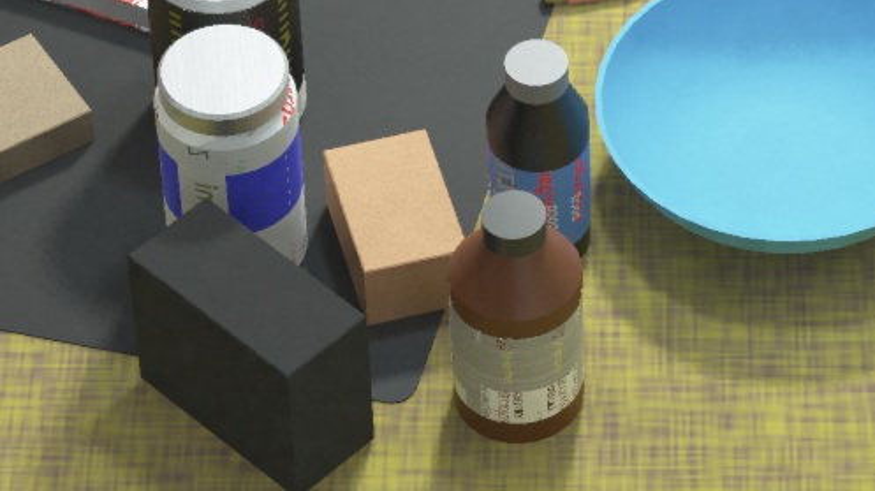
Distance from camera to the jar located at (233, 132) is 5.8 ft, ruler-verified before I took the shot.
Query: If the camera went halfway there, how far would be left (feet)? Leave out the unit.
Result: 2.9
